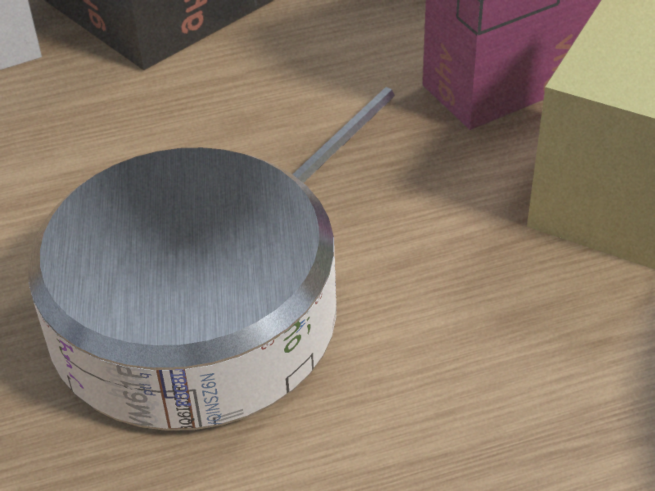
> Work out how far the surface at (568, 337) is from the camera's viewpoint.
0.339 meters
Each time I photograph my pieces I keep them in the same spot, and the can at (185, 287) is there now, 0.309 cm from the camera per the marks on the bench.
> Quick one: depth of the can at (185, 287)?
That 0.309 cm doesn't fit this picture. I'd estimate 0.309 meters.
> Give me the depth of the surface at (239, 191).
0.335 meters
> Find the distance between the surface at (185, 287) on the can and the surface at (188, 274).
0.005 meters
